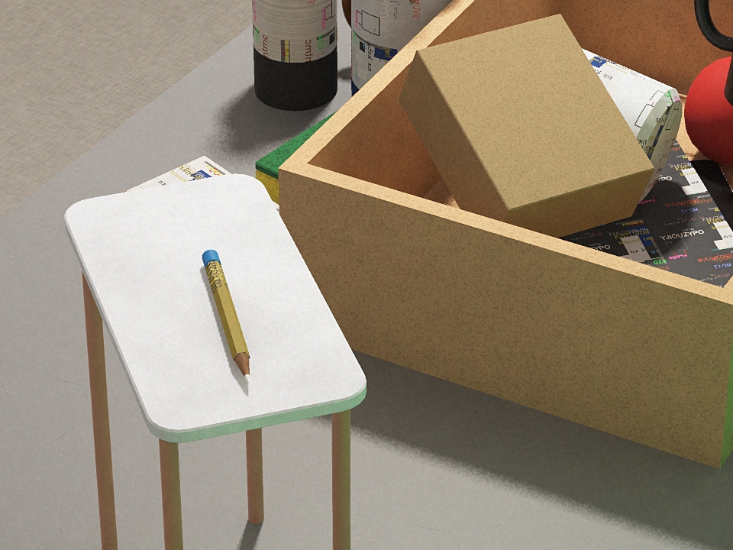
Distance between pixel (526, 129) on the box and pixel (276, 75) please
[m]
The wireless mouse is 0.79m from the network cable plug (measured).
0.32
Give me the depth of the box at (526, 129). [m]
1.66
